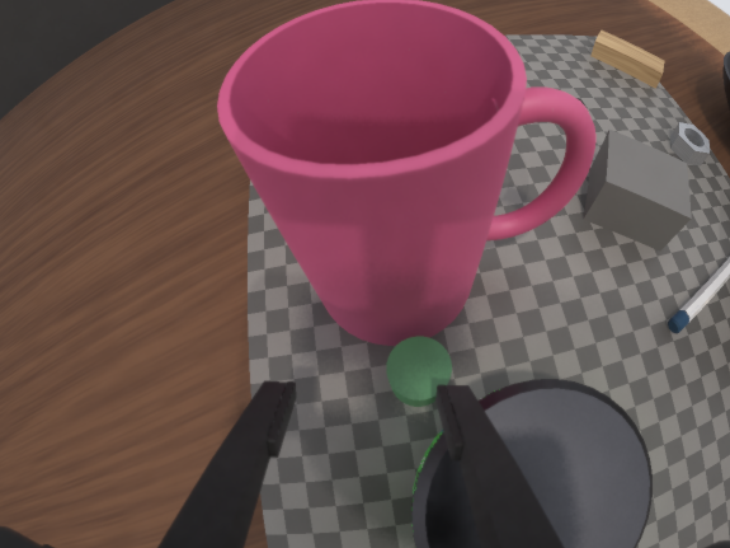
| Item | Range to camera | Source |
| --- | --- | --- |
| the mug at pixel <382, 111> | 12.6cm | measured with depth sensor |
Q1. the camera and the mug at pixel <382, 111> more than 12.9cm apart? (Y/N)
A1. N.

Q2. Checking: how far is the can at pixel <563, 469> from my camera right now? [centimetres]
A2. Depth: 9.5cm.

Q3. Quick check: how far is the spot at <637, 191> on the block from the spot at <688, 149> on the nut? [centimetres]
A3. It comes to 9.2cm.

